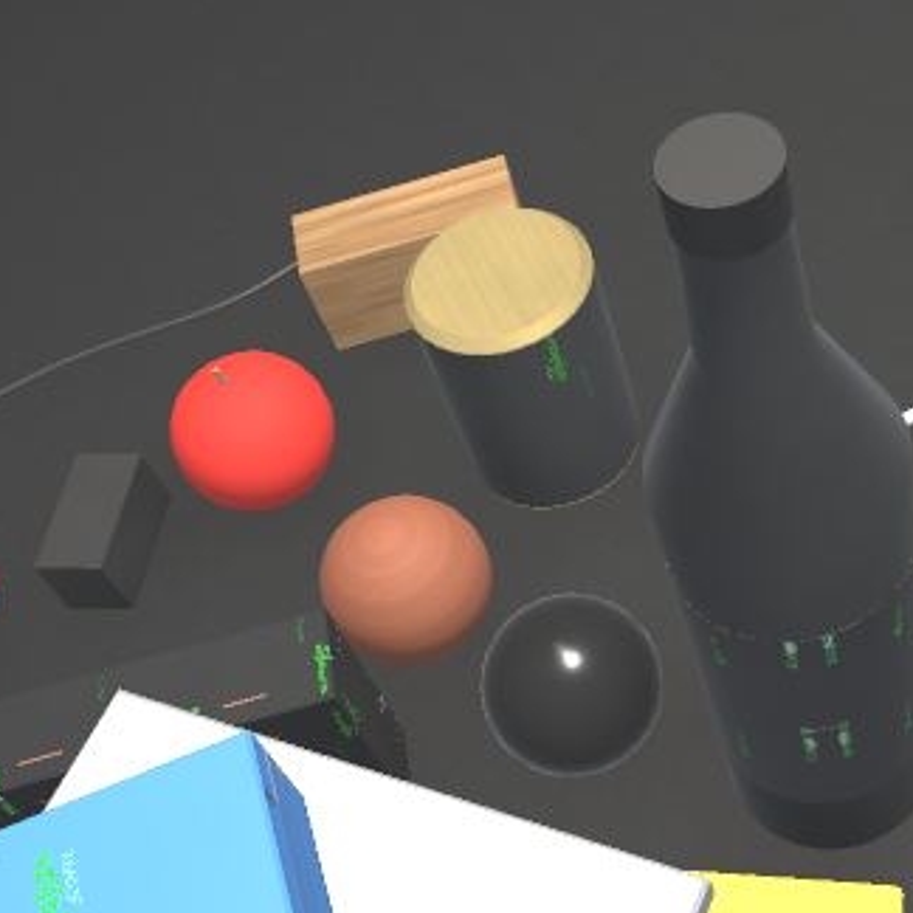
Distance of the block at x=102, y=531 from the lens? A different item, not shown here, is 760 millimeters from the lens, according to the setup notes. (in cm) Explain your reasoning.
Real span: about 4.2 cm
Edge pixels: (55, 514), (154, 548)
Span in the image = sqrt((154 - 55)^2 + (548 - 514)^2) = 105 px
Focal length: about 1660 px
Distance = focal length * real span / span in the image = 1660 * 4.2 / 105 = 66.4 cm
